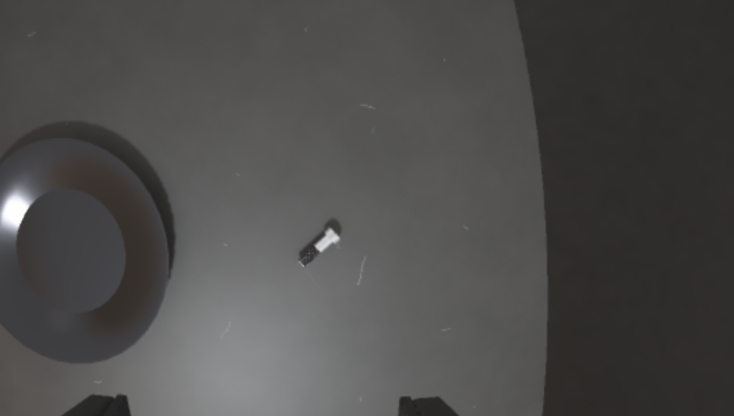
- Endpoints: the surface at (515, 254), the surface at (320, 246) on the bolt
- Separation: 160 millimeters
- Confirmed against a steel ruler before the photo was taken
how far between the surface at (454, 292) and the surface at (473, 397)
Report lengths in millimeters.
About 101 millimeters
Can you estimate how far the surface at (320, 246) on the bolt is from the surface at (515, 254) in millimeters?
160 millimeters
